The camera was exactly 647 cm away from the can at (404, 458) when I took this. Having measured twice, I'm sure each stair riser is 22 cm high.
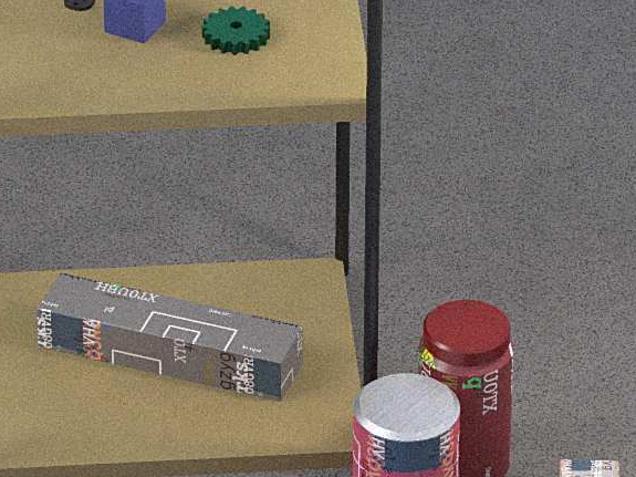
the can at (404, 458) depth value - 647 cm.
